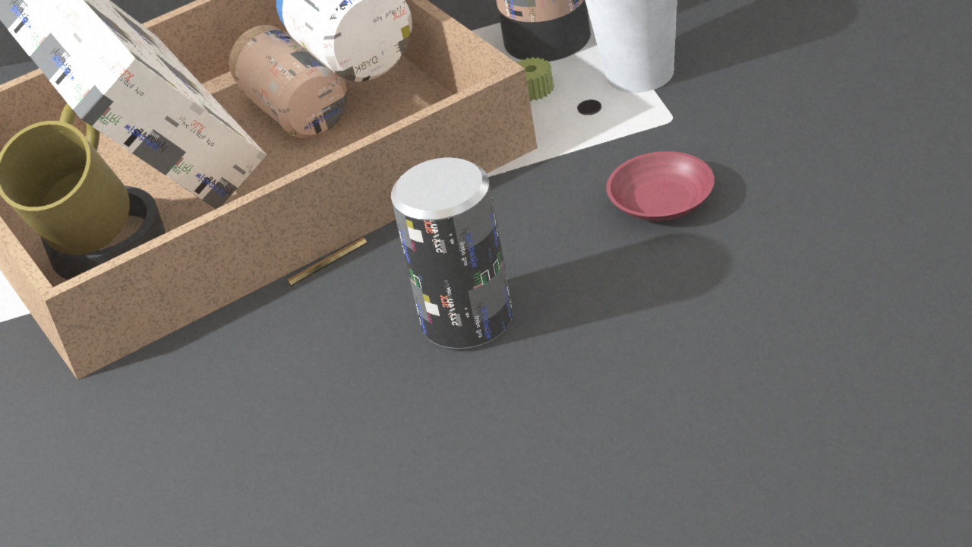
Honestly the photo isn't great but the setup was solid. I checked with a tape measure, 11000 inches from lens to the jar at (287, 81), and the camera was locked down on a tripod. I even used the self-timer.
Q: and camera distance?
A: That 11000 inches doesn't fit this picture. I'd estimate 53.5 inches.
